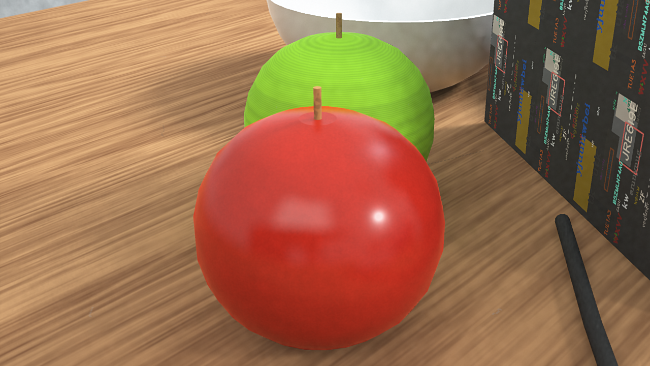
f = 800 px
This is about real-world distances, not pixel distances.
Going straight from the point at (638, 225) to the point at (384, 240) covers 0.129 meters.
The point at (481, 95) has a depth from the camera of 0.497 meters.
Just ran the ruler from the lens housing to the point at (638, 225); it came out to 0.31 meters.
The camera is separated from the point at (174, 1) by 0.73 meters.
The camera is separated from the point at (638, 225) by 0.31 meters.
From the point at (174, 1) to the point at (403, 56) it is 0.441 meters.
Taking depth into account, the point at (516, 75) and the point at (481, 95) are 0.09 meters apart.
